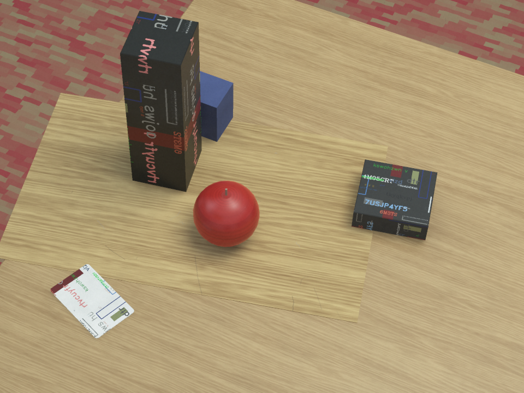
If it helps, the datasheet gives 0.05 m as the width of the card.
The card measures 0.05 m across.
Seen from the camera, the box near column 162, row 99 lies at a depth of 1.23 m.
